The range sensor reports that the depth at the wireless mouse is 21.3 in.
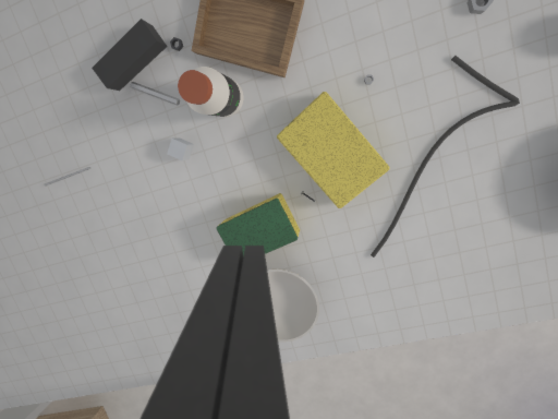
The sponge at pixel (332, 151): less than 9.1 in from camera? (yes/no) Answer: No.
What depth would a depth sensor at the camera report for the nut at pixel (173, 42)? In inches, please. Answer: About 15 in.
